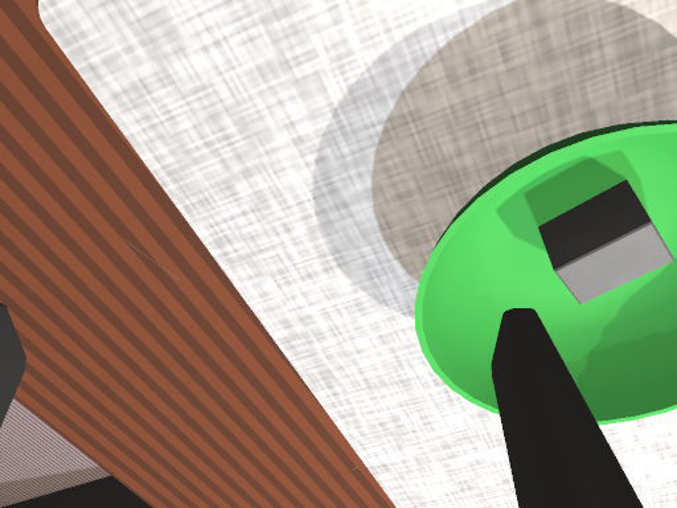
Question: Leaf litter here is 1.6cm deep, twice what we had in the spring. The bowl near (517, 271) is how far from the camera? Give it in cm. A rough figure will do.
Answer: 30cm

